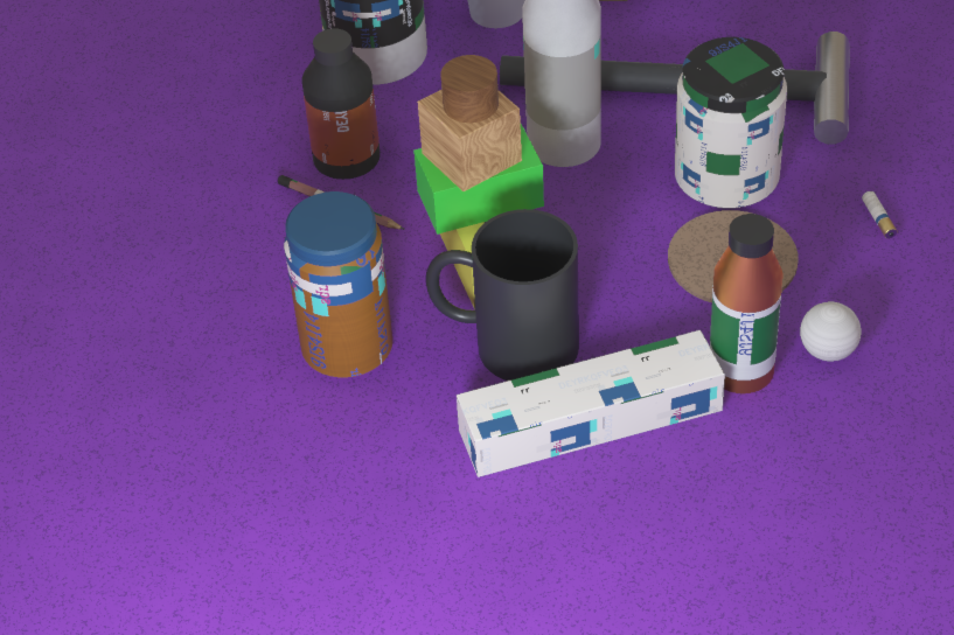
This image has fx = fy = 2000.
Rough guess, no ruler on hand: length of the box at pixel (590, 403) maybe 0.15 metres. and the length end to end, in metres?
0.19 metres
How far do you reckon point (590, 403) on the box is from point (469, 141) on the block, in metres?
0.21 metres
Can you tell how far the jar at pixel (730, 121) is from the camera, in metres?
1.5 metres
